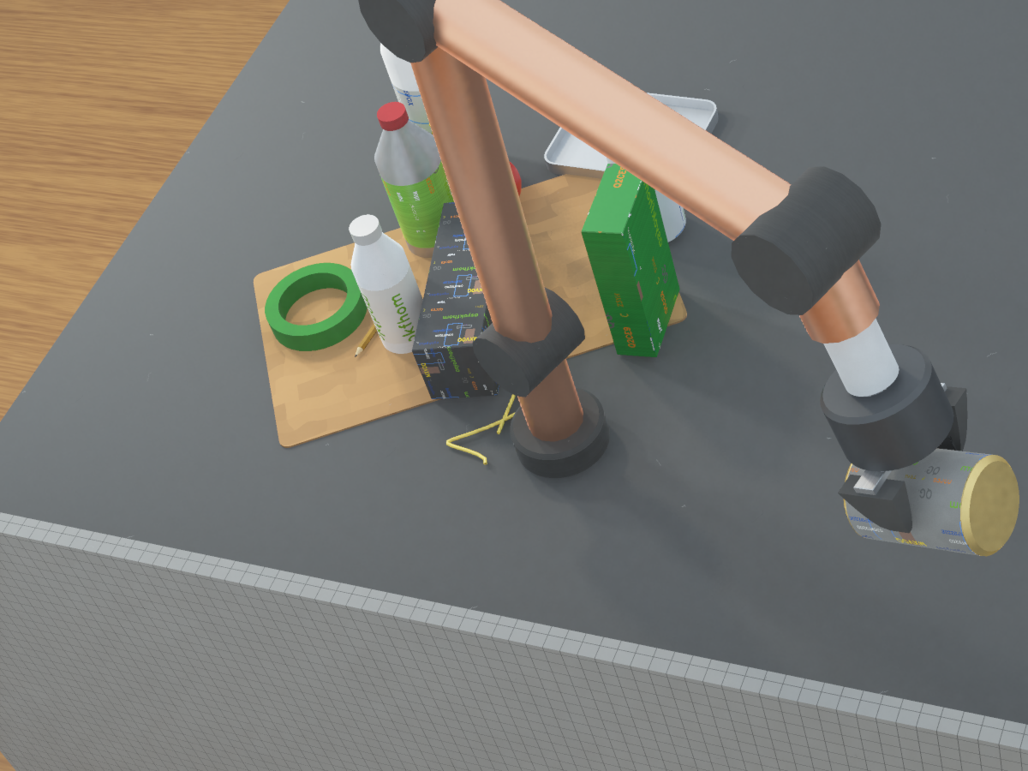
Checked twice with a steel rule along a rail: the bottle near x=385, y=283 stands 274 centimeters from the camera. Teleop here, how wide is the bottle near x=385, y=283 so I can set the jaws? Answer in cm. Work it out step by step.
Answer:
Depth = 274.0 cm (as stated)
Opposite edges: (362, 293), (412, 273)
Size in pixels = √((412 - 362)² + (293 - 273)²) = 54 px
Focal length ≈ 1970 px
Physical size = depth × size in pixels / focal length = 274.0 × 54 / 1970 = 7.5 cm
